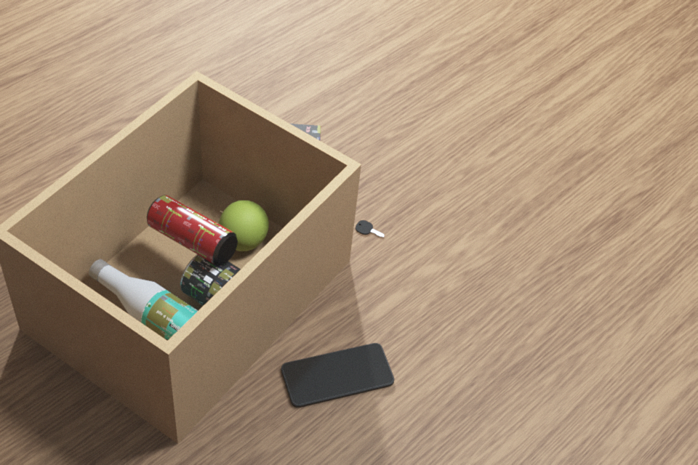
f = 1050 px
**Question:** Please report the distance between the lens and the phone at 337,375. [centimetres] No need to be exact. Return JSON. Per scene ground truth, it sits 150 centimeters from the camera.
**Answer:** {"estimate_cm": 150}

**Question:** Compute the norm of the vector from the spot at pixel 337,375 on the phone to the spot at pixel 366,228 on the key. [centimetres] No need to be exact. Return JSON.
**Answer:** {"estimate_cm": 28}

